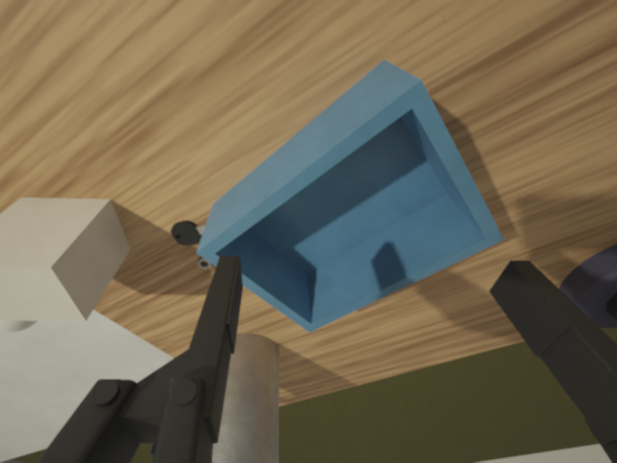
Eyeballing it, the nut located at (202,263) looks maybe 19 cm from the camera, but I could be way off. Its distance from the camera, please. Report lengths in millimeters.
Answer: Approximately 216 mm.
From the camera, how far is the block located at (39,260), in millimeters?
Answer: Around 132 mm.
